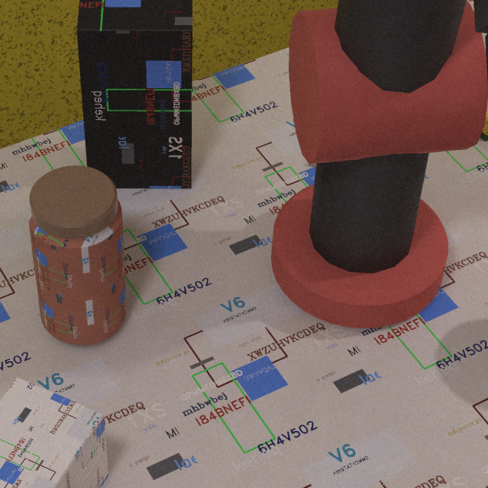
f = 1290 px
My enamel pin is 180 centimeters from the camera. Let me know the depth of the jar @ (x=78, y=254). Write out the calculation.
Physical size ~ 6.4 cm
Endpoints: (33, 257), (123, 252)
Size in pixels = sqrt((123 - 33)**2 + (257 - 252)**2) = 90 px
Distance from the camera = focal length * physical size / size in pixels = 1290 * 6.4 / 90 = 91.7 cm
